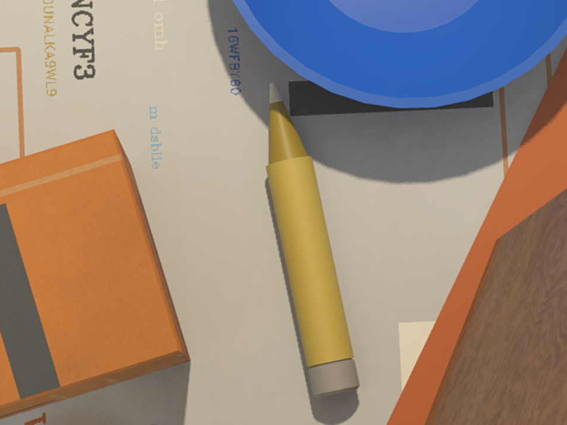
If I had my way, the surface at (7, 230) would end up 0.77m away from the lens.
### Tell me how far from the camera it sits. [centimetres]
56.4

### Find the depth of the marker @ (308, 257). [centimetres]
63.2

